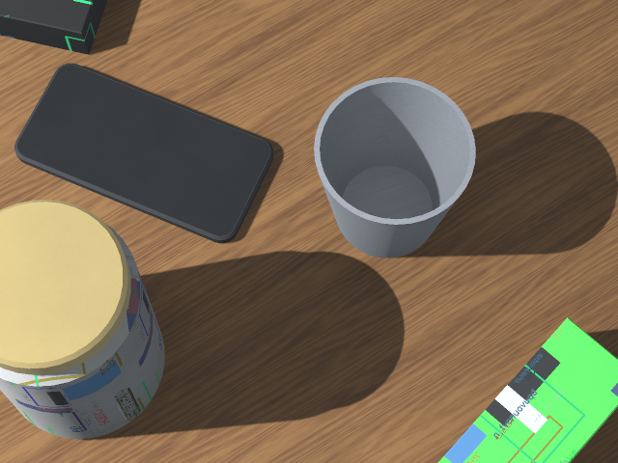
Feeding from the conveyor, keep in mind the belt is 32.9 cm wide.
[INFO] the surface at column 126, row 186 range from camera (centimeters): 77.9
